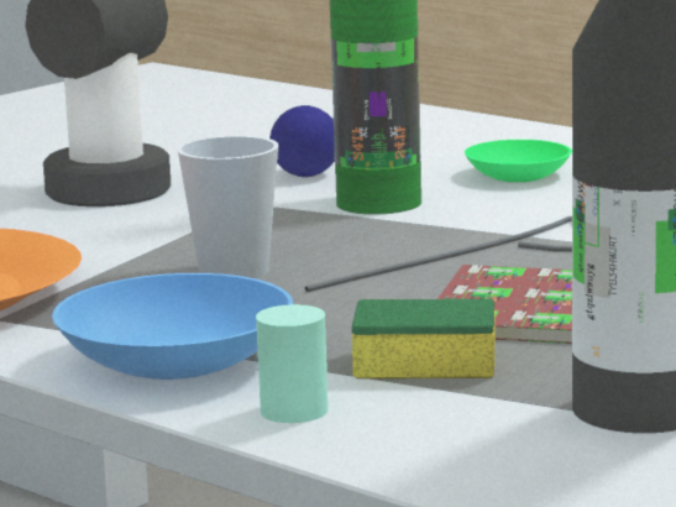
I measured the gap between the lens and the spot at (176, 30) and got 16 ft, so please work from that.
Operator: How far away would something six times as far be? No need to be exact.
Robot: 96 ft
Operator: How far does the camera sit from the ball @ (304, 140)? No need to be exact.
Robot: about 6 ft
